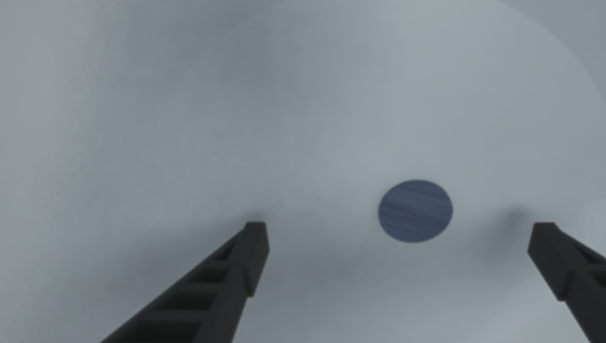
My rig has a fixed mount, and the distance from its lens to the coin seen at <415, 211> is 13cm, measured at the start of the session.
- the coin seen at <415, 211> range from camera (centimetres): 13
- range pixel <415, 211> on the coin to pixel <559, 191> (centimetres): 6
